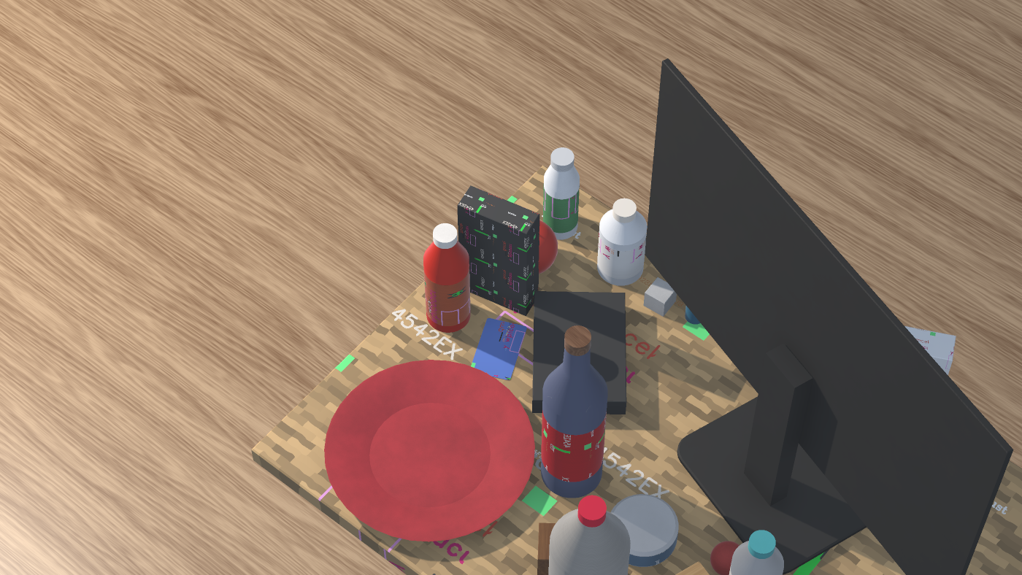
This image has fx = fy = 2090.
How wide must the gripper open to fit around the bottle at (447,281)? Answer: Roughly 0.06 m.
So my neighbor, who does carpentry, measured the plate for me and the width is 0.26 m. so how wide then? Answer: I'll go with the given 0.26 m.
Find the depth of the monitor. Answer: That's 2.34 m.
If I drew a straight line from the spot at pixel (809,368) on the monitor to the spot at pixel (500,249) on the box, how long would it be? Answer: I get 0.47 m.
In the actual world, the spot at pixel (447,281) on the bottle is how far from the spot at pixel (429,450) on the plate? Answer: Straight line: 0.21 m.
